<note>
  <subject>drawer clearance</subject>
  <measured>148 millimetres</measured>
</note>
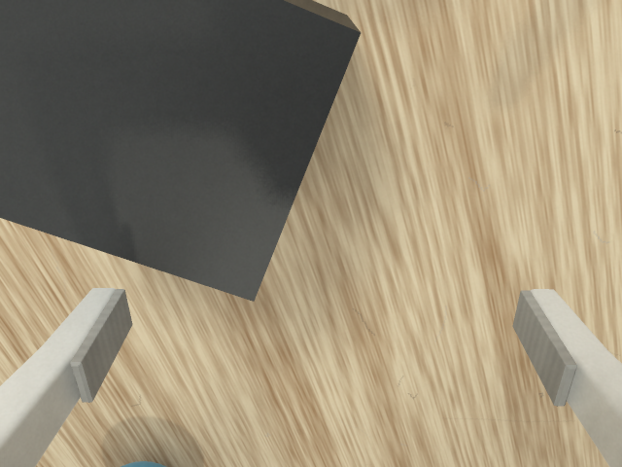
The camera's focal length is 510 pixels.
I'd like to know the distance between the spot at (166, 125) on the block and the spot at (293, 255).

about 85 millimetres

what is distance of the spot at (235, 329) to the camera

about 185 millimetres

